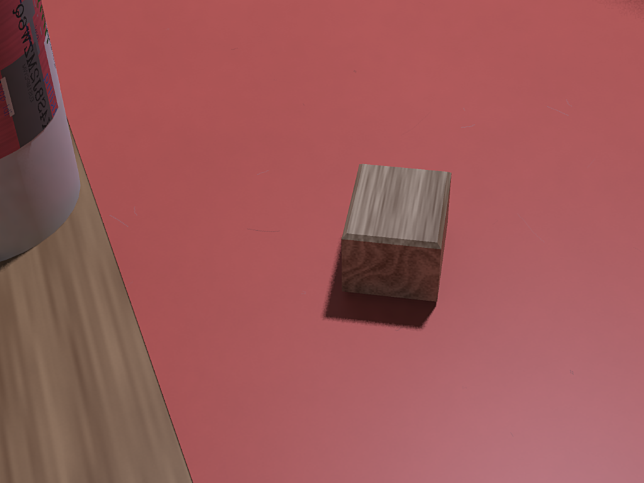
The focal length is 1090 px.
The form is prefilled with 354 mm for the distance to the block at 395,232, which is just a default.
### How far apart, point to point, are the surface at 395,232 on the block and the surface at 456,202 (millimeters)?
56 mm

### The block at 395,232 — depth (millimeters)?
337 mm

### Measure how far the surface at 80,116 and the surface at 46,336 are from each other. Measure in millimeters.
117 mm

